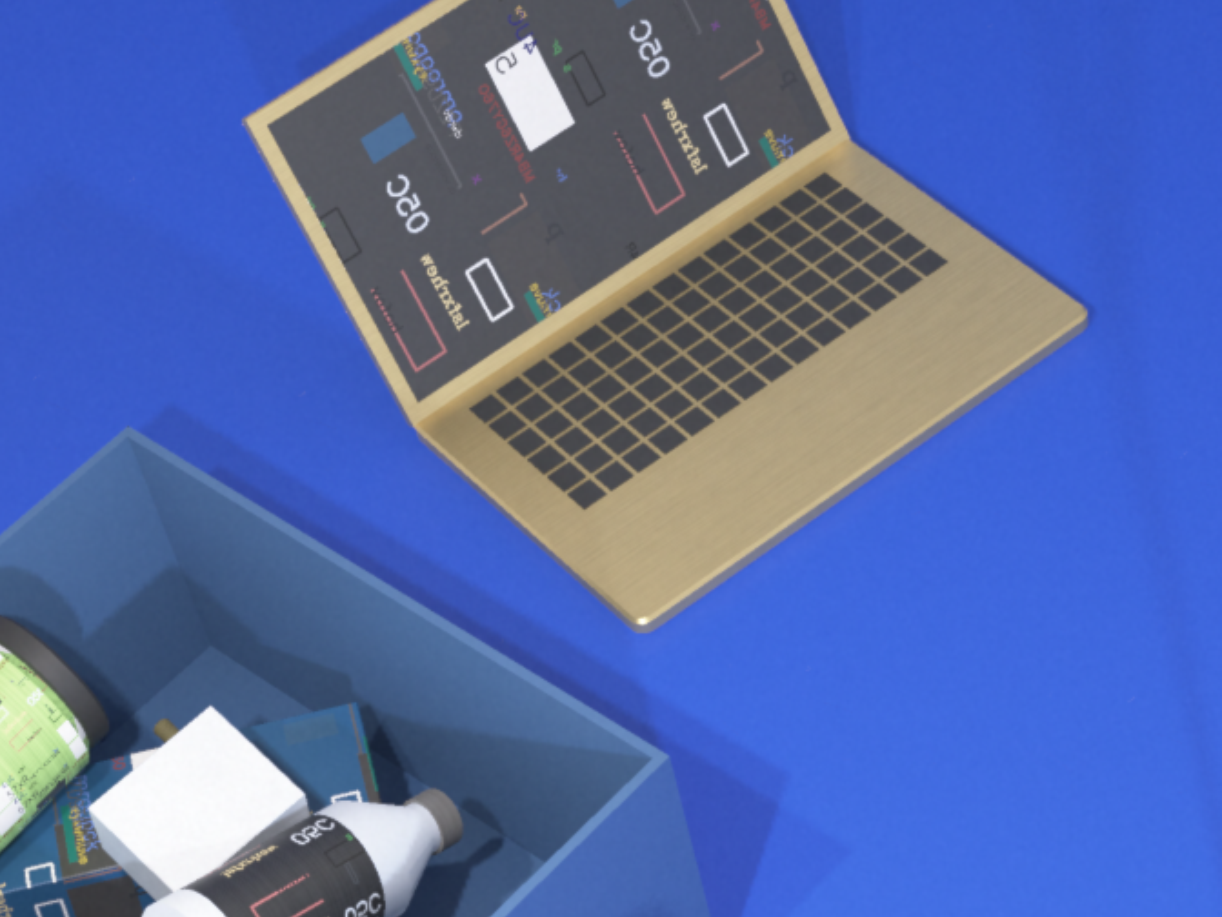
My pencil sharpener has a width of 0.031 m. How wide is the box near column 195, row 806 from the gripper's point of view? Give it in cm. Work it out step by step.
Depth ≈ 168.7 cm
Edge pixels: (127, 871), (264, 757)
Apparent size = √((264 - 127)² + (871 - 757)²) = 178 px
Focal length ≈ 3520 px
Physical size = depth · apparent size / focal length = 168.7 · 178 / 3520 = 8.5 cm
